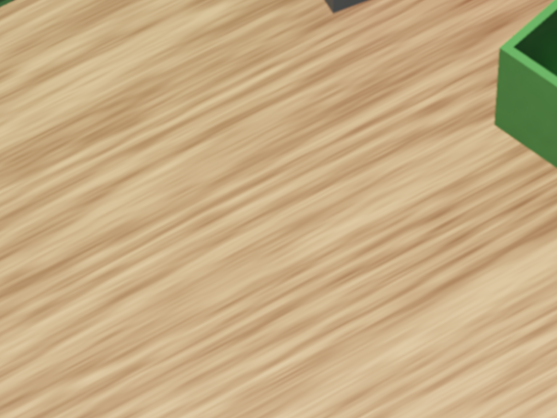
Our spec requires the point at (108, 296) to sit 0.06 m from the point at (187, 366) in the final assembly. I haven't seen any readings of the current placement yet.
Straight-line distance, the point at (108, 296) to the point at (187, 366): 0.07 m.
